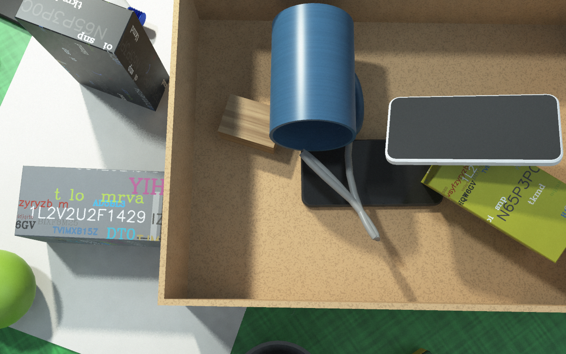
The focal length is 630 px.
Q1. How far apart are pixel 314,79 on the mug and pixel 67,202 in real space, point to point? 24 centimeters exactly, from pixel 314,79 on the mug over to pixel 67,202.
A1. 24 centimeters

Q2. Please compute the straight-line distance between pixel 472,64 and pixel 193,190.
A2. 31.3 centimeters

